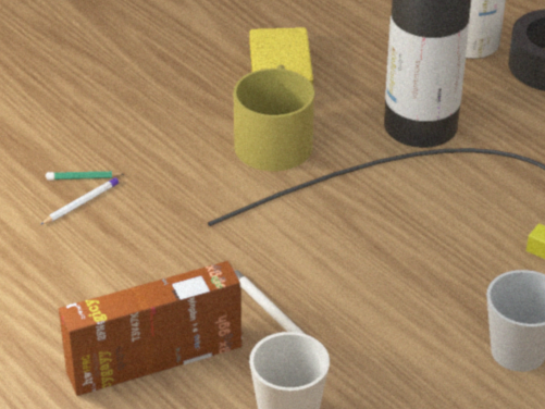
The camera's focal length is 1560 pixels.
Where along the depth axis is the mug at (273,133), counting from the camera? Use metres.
1.75
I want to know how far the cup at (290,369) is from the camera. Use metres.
1.49
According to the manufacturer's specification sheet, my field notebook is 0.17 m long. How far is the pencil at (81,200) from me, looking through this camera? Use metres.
1.74
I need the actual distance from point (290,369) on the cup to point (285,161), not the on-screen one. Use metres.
0.36
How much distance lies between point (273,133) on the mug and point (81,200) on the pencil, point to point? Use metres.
0.23
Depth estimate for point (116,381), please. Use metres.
1.54
